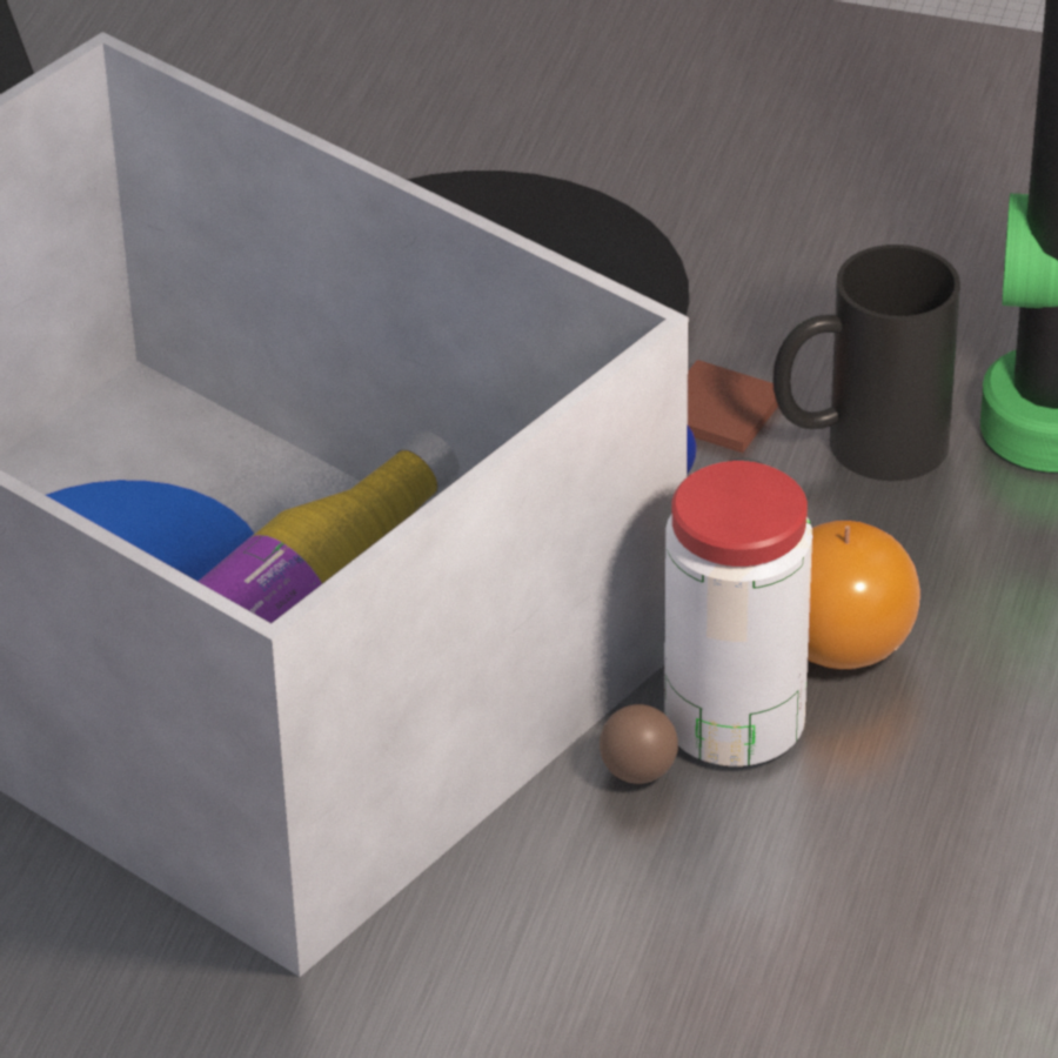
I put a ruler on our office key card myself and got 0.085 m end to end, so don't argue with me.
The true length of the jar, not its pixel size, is 0.16 m.
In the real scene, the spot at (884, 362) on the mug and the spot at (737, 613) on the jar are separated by 0.25 m, point to point.
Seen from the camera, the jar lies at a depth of 1.92 m.
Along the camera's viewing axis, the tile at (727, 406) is 2.2 m out.
